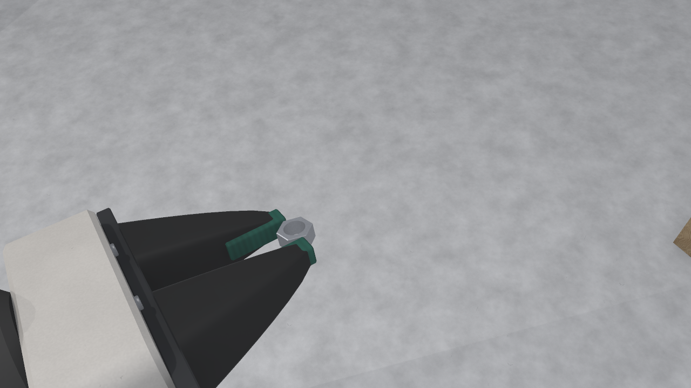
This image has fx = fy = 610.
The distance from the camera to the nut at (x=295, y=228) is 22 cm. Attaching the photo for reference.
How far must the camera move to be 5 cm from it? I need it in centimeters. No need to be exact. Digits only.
17
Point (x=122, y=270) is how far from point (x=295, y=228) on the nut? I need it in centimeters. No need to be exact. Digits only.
6
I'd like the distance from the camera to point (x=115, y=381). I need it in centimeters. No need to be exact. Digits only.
15
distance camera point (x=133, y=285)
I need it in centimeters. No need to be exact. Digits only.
19
